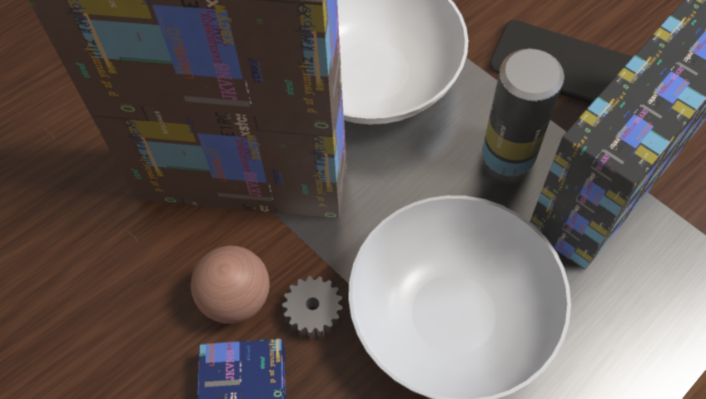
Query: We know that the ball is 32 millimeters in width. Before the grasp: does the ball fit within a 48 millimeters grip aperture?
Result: yes
